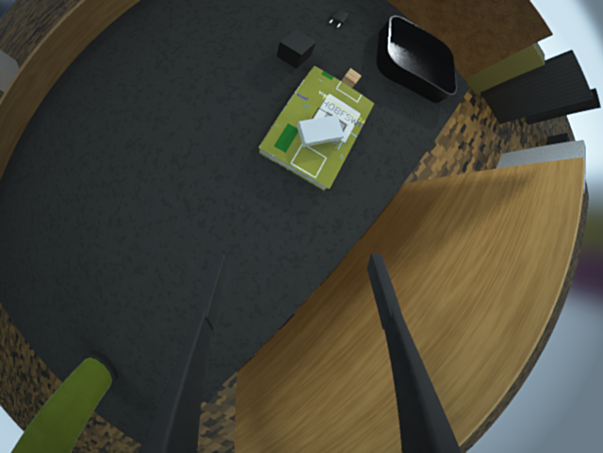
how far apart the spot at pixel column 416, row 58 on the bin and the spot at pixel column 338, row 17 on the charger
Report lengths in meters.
Approximately 0.207 metres

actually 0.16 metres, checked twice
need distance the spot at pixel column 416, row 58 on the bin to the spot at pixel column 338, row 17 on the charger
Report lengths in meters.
0.16 metres

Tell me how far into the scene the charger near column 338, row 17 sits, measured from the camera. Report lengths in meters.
Approximately 0.282 metres

